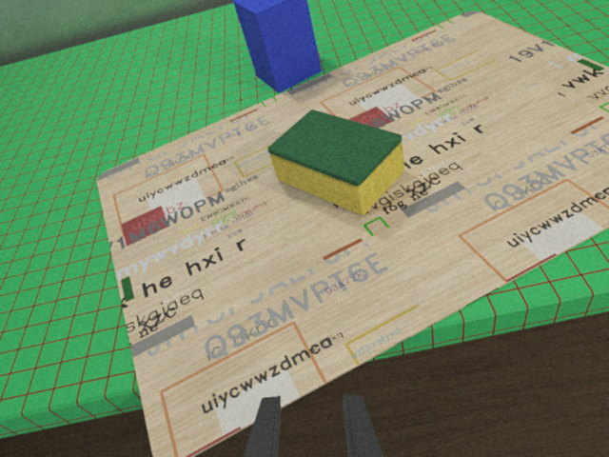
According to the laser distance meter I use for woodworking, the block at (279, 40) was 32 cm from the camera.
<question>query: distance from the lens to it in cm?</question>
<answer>32</answer>
